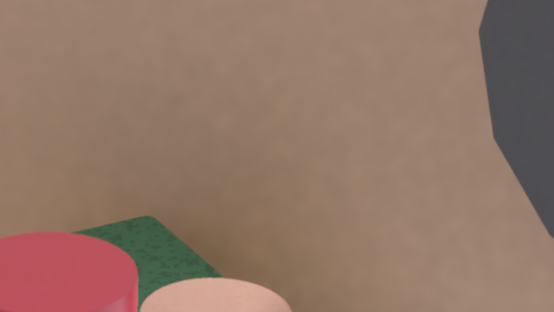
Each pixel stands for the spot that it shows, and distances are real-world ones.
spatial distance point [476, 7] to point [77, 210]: 5.5 in
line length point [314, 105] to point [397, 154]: 1 in
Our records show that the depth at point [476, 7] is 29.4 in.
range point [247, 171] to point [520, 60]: 8.1 in
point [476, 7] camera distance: 29.4 in
